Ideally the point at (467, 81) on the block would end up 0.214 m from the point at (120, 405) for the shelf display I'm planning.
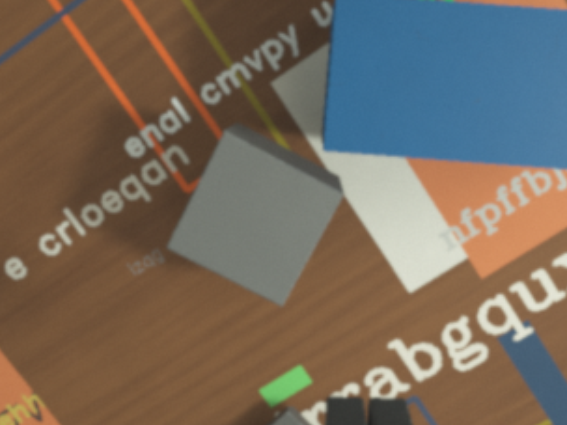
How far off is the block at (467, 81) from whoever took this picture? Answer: about 0.181 m
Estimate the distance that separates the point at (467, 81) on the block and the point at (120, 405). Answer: about 0.158 m
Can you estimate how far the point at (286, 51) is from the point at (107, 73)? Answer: about 0.056 m
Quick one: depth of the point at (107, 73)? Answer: about 0.224 m
